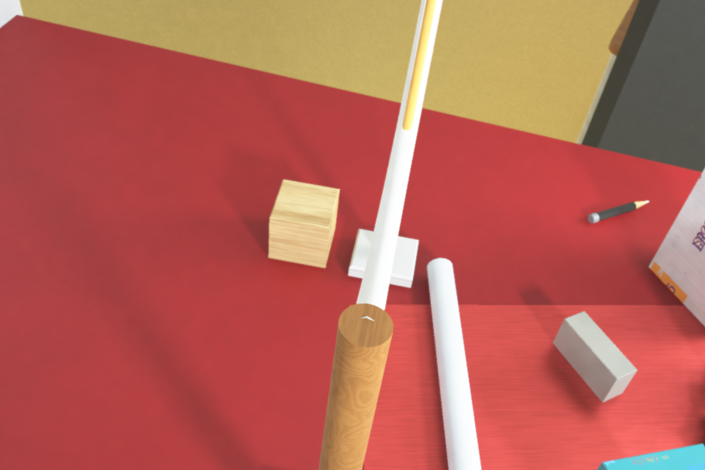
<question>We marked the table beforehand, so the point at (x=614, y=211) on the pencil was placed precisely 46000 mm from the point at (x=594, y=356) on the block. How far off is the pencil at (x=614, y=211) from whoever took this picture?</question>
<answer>That's 800 mm.</answer>
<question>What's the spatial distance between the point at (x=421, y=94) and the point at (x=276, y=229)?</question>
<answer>About 265 mm, straight-line.</answer>
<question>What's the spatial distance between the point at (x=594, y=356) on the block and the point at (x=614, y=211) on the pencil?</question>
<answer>That 46000 mm doesn't fit this picture. I'd estimate 234 mm.</answer>
